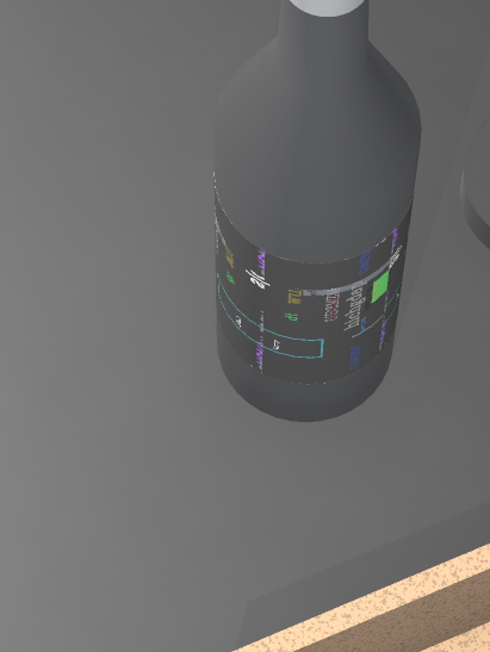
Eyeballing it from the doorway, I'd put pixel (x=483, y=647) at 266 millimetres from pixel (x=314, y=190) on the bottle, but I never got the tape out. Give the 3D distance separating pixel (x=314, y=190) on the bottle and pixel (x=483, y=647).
233 millimetres.

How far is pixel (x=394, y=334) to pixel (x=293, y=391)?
51 millimetres.

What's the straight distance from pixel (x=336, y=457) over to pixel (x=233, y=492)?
47 millimetres.

